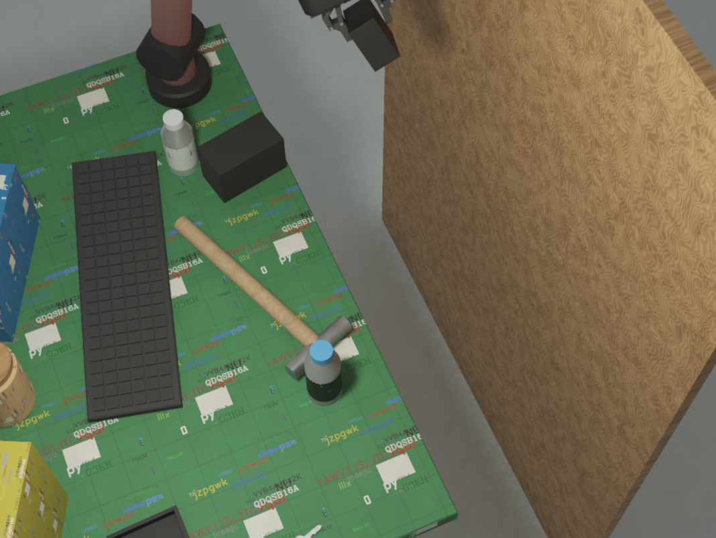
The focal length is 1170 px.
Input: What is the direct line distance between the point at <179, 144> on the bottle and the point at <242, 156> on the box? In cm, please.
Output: 10
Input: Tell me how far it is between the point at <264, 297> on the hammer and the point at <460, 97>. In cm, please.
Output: 50
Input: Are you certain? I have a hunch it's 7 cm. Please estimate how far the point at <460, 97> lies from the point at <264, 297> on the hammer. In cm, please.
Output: 50
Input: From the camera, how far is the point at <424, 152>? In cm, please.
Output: 224
